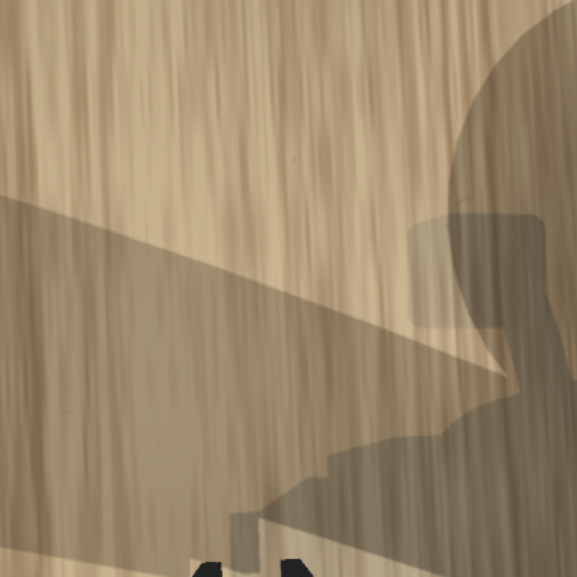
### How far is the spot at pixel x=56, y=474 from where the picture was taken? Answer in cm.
13.5 centimeters

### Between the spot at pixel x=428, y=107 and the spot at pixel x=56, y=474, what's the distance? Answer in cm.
16.3 centimeters

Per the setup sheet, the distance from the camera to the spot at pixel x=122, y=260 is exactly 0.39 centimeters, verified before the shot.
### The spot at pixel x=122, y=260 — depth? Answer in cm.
That 0.39 centimeters doesn't fit this picture. I'd estimate 14.4 centimeters.

